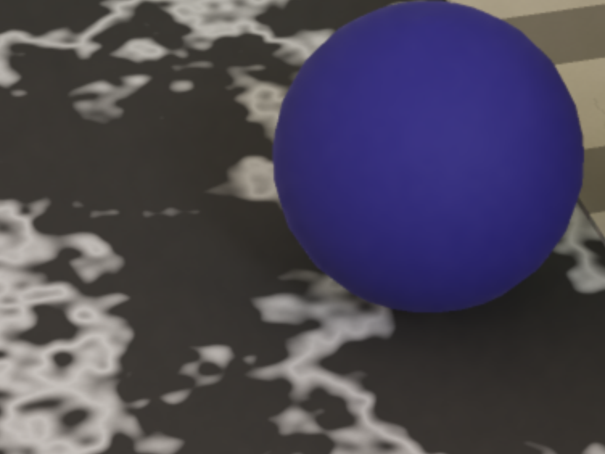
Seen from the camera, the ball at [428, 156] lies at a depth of 28.3 cm.
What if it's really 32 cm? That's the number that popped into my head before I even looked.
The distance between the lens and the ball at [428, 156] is 28.3 cm.
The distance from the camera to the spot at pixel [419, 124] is 28.4 cm.
